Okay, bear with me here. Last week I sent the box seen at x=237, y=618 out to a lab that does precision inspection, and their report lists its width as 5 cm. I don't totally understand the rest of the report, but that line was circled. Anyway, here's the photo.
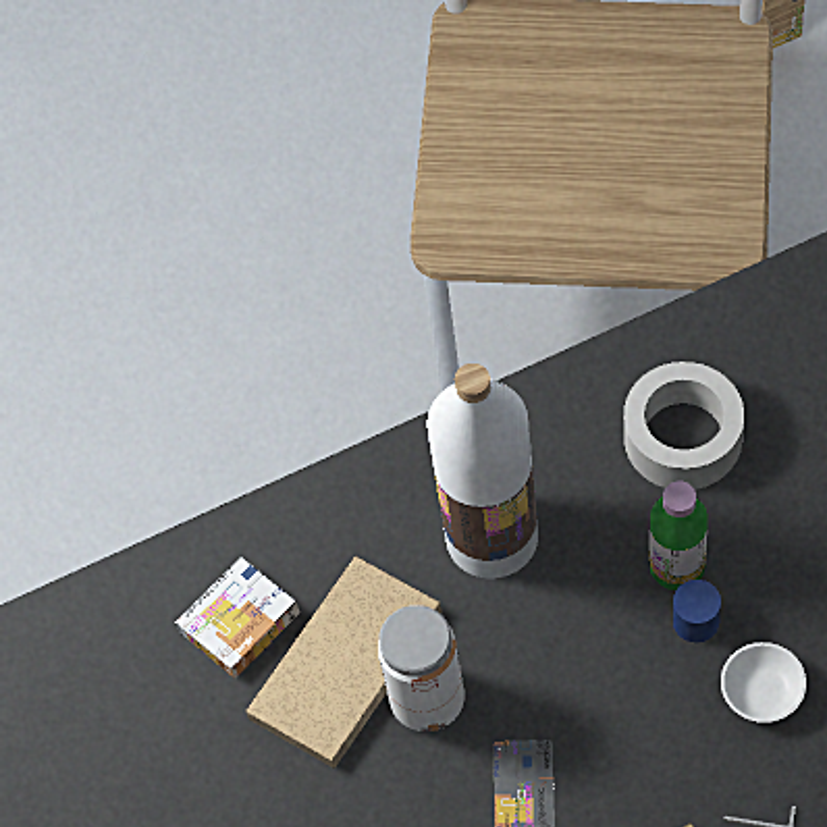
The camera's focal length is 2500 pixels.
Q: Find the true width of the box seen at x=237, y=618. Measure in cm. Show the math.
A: True span = 5.0 cm (given)
No estimate is needed, so the answer is 5.0 cm.
